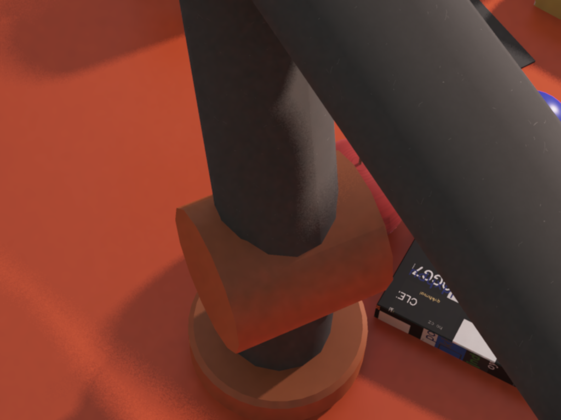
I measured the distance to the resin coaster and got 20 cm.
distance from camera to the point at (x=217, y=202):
67.3 cm.
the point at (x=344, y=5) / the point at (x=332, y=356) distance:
39.5 cm.
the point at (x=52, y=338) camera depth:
84.3 cm.
